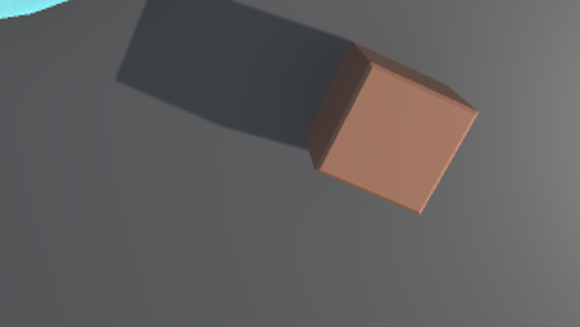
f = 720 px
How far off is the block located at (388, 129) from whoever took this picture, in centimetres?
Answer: 21.3 cm.
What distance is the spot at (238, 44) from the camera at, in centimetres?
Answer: About 23.7 cm from the camera.
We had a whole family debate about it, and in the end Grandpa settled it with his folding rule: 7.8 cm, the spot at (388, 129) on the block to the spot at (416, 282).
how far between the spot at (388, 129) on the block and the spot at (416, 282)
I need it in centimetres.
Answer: I get 7.8 cm.
